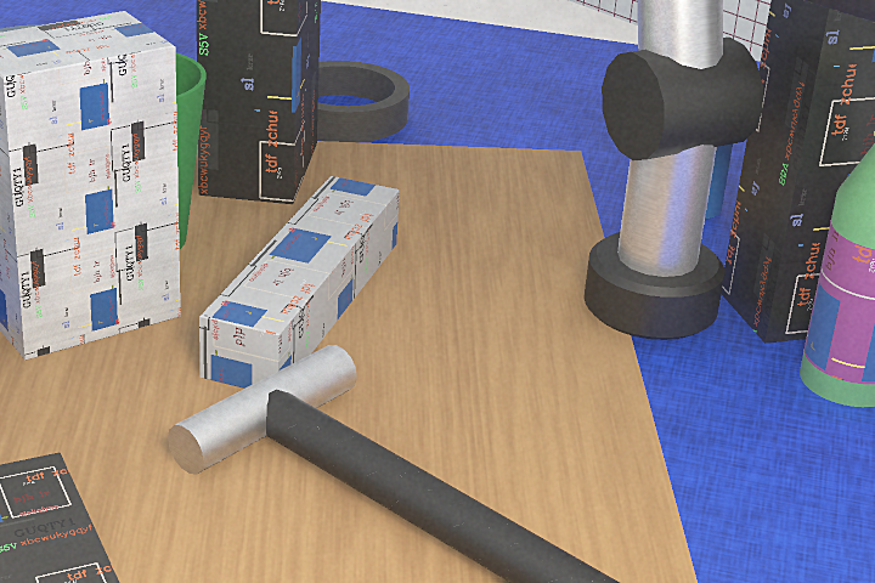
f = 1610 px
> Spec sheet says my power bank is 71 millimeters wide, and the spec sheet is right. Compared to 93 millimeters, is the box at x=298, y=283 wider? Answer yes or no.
No
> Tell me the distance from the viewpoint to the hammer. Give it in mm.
778 millimeters
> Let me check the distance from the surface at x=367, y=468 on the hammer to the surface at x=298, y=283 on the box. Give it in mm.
151 millimeters
